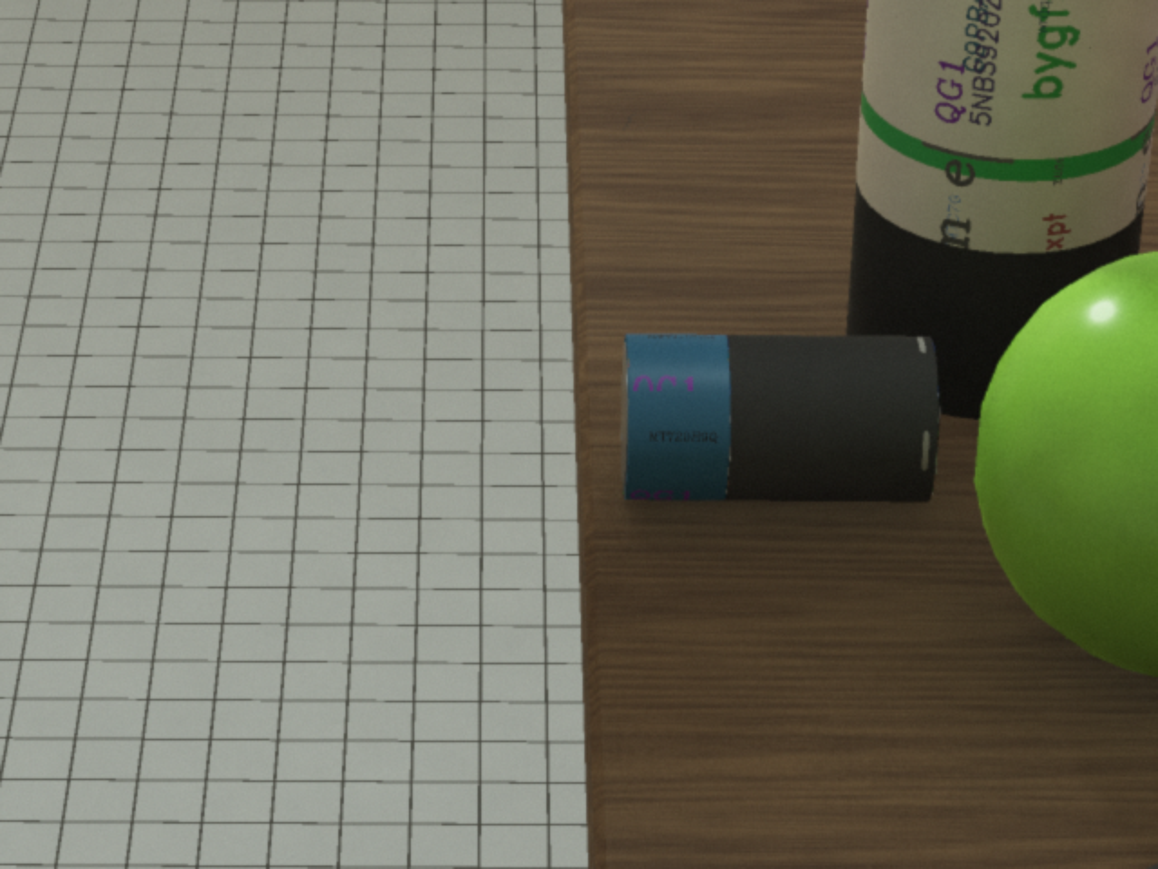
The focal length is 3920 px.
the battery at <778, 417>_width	32 millimetres
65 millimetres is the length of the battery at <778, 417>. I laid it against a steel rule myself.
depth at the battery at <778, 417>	804 millimetres
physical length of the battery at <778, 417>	65 millimetres
